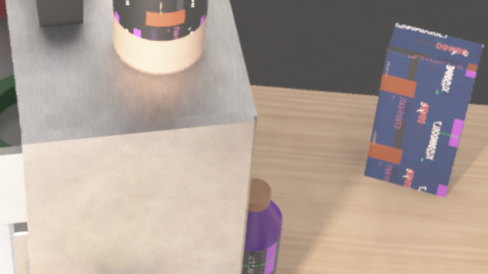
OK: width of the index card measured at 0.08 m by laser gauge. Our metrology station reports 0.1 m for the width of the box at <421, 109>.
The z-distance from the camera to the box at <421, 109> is 1.9 m.
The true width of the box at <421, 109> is 0.1 m.
